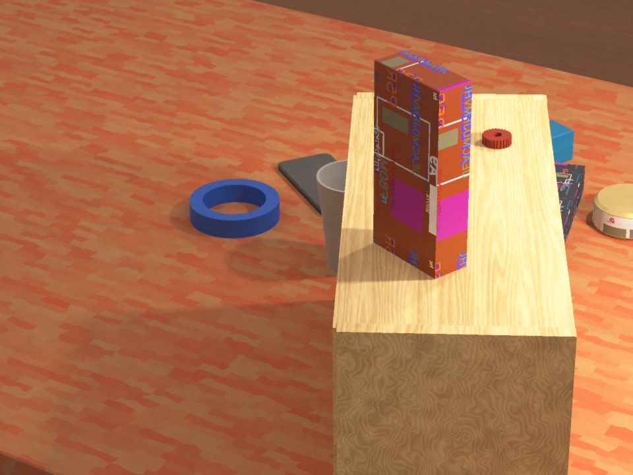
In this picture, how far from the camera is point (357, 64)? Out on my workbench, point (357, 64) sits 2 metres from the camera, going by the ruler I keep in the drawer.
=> 2 metres
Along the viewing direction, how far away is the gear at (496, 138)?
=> 1.39 metres
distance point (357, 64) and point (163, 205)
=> 0.37 metres
